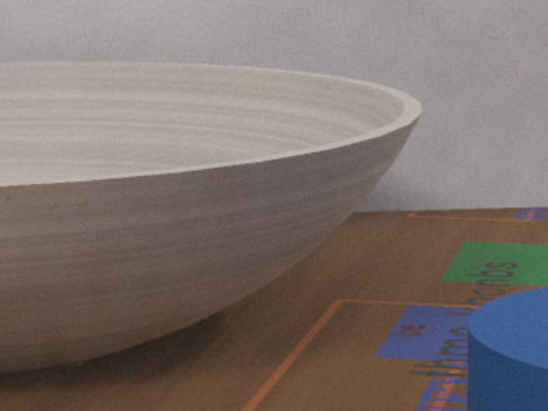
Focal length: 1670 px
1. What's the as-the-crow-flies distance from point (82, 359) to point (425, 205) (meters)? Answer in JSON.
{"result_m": 0.149}
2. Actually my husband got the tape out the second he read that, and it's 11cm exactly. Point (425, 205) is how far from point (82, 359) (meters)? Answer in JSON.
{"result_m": 0.11}
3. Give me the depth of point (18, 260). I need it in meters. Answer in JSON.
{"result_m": 0.171}
